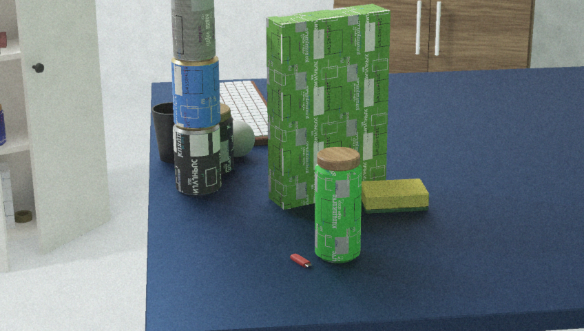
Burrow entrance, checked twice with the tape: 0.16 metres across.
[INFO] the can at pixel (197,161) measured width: 0.07 metres
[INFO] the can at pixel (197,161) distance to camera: 1.74 metres
